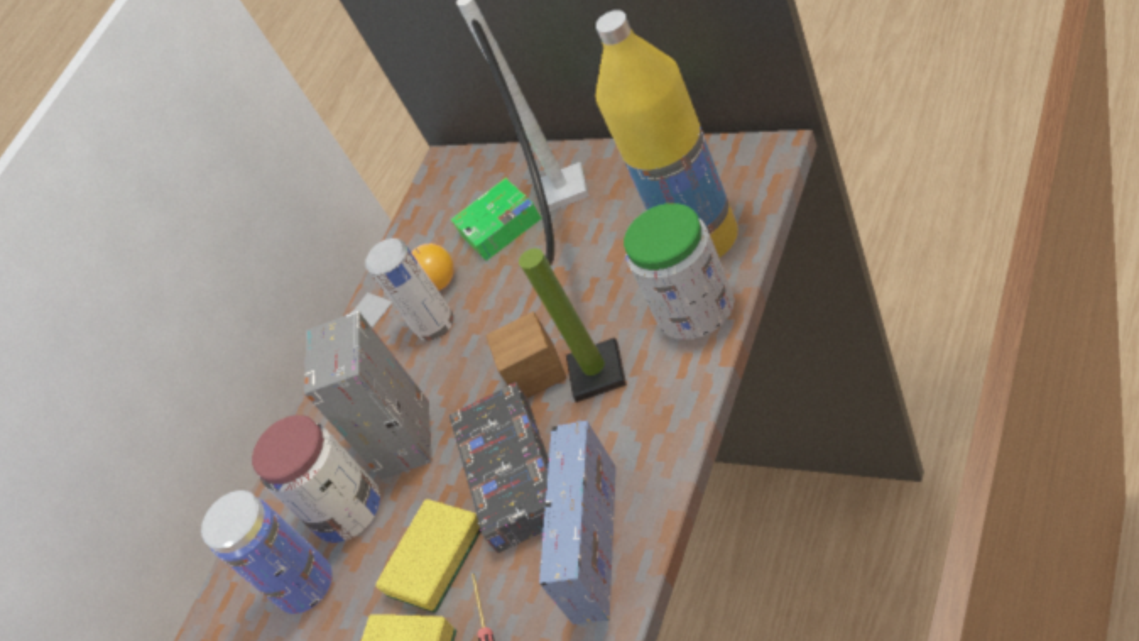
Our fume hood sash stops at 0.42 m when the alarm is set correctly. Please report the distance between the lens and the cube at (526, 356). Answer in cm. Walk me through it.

Real size ≈ 6.4 cm
Edges: (499, 370), (552, 343)
Size in the image = √((552 − 499)² + (370 − 343)²) = 59 px
Focal length ≈ 1230 px
Distance = focal length × real size / size in the image = 1230 × 6.4 / 59 = 133.4 cm
